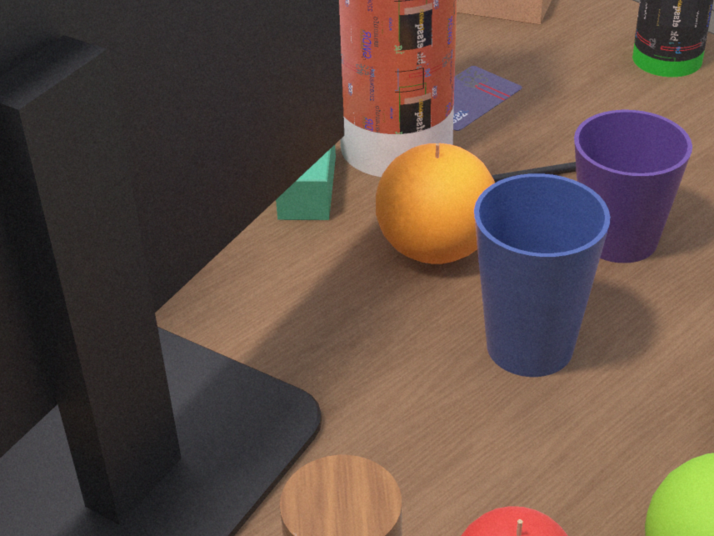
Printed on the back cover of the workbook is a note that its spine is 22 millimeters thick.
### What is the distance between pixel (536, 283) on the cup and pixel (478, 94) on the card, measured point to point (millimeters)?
345 millimeters

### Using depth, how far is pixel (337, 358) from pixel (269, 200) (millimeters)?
111 millimeters

